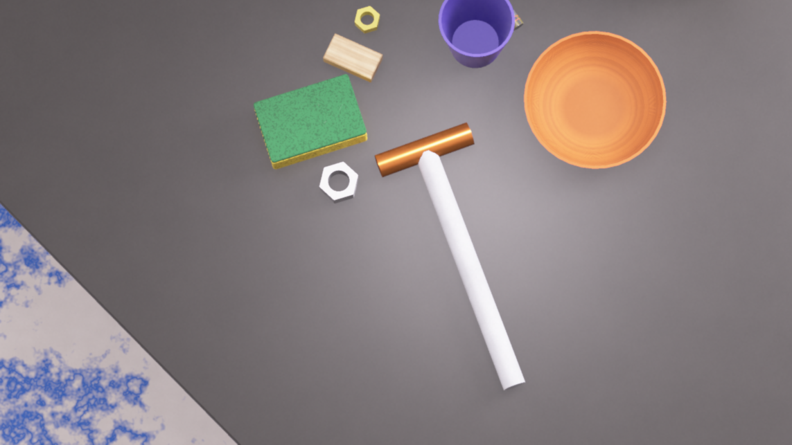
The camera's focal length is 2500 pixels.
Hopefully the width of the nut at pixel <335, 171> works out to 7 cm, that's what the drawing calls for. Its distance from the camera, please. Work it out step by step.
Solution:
Actual span ≈ 4.3 cm
Opposite edges: (320, 188), (357, 177)
Span in pixels = √((357 − 320)² + (188 − 177)²) = 39 px
Depth = focal length × actual span / span in pixels = 2500 × 4.3 / 39 = 275.6 cm
